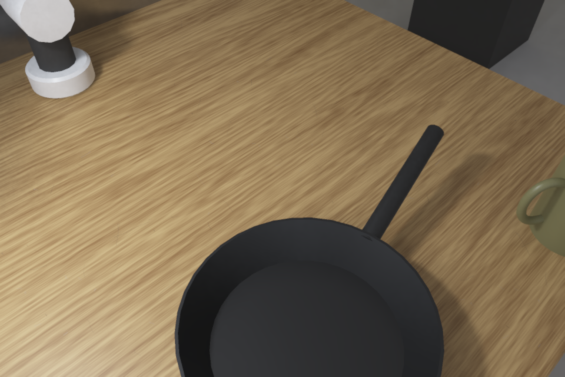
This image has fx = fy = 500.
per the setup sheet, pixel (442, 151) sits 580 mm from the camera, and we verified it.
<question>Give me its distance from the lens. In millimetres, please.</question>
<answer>The depth is 580 mm.</answer>
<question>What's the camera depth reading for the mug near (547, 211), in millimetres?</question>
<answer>474 mm.</answer>
